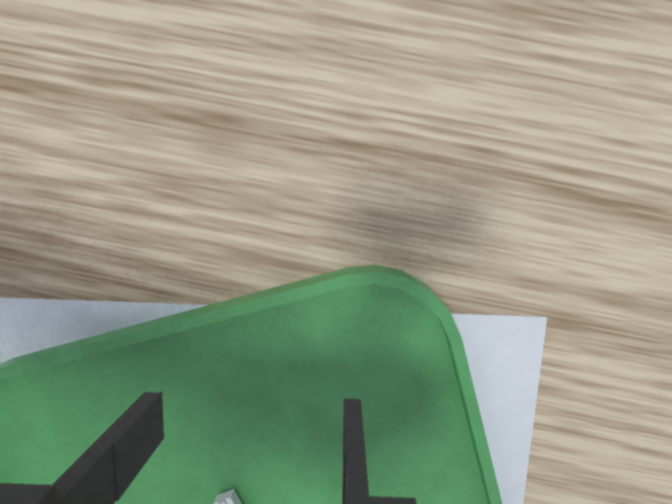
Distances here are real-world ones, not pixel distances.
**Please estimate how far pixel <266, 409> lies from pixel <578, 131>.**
Just about 23 cm.

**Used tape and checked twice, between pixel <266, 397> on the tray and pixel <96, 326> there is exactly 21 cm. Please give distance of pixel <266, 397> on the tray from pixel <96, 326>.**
21 cm, as you mentioned.

